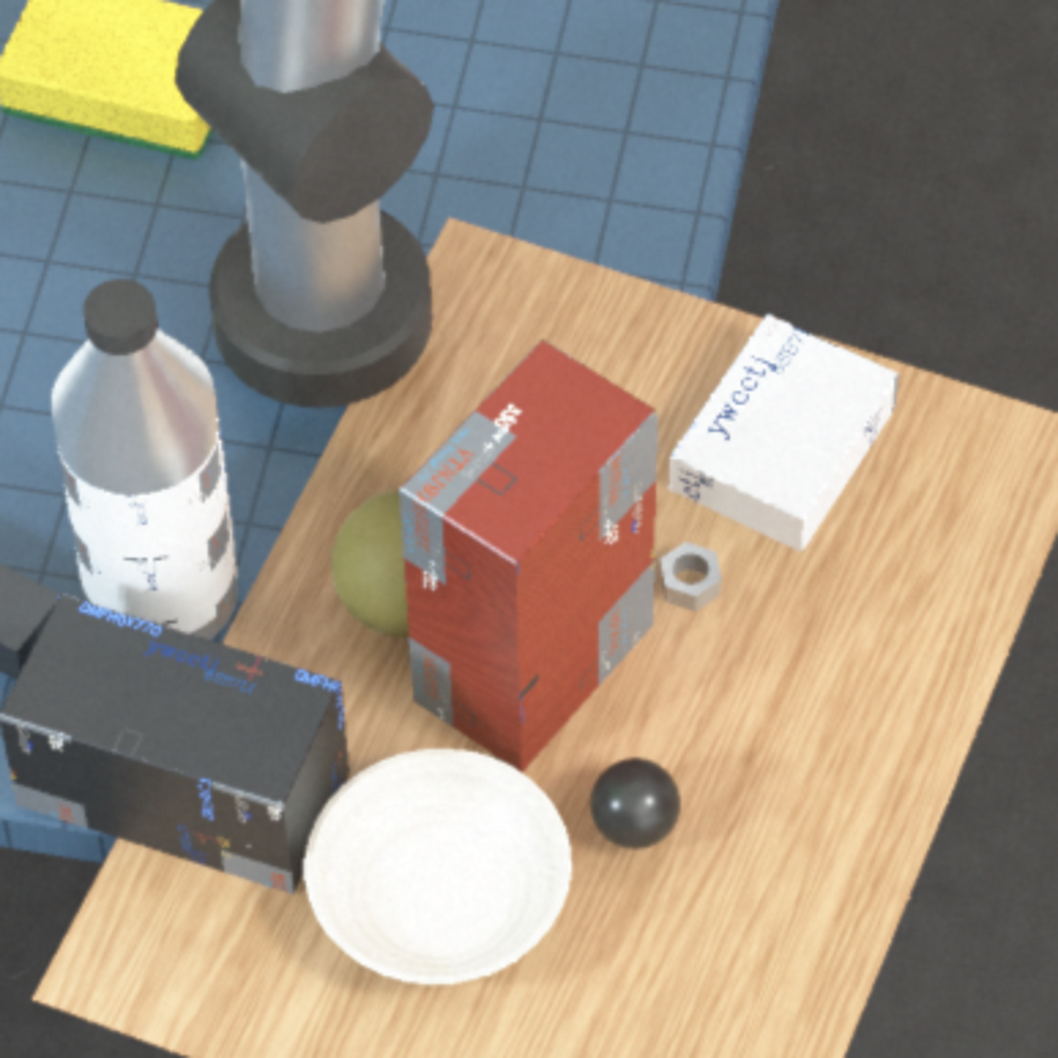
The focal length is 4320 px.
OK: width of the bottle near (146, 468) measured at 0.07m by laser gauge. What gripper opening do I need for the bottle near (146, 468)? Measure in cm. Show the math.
True size = 7.0 cm (as stated)
No estimate is needed, so the answer is 7.0 cm.
